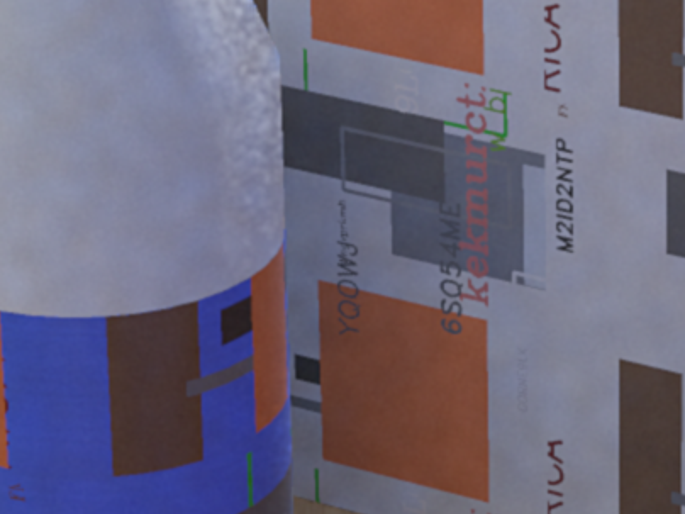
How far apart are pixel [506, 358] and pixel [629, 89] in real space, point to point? 3in
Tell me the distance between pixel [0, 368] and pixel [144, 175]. 2in
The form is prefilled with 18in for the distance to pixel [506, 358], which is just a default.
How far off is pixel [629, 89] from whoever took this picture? 48in
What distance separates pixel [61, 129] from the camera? 41in
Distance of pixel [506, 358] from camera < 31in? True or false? false
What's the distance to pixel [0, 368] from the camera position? 42in
